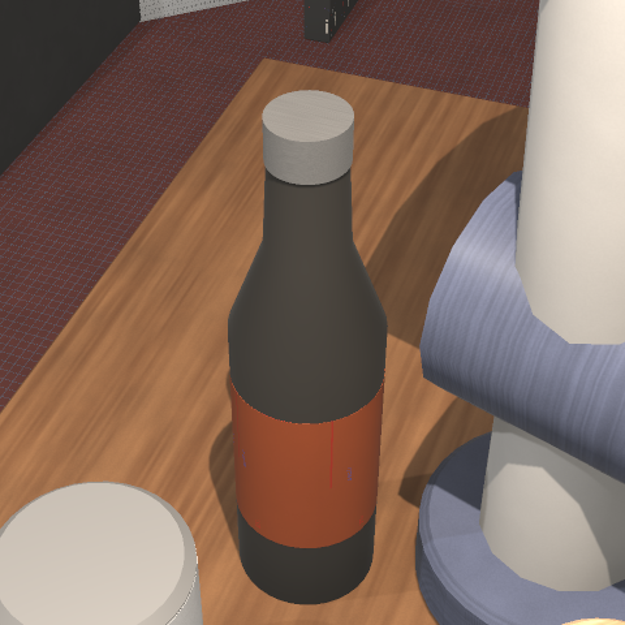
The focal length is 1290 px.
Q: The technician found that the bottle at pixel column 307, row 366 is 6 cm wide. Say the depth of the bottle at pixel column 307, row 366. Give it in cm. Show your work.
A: Actual size ≈ 6.0 cm (given)
Opposite edges: (228, 347), (386, 347)
Apparent size = 386 - 228 = 158 px
Distance from the camera = focal length × actual size / apparent size = 1290 × 6.0 / 158 = 49.0 cm
